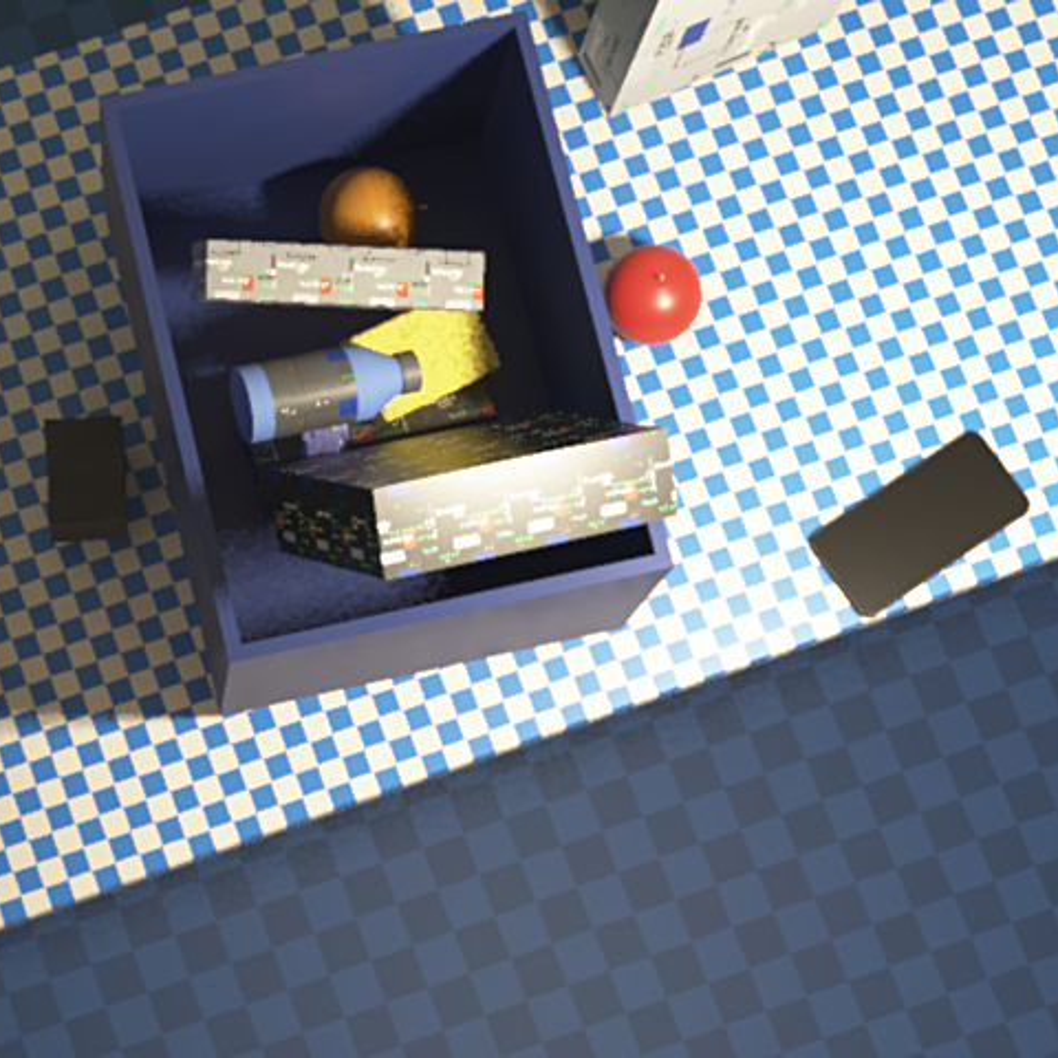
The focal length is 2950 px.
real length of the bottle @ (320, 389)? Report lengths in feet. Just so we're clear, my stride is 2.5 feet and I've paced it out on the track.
0.4 feet.
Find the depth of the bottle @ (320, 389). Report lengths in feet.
6.5 feet.
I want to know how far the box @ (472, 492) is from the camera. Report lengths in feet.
6.1 feet.
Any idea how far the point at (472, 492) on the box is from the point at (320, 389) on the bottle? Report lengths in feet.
0.5 feet.
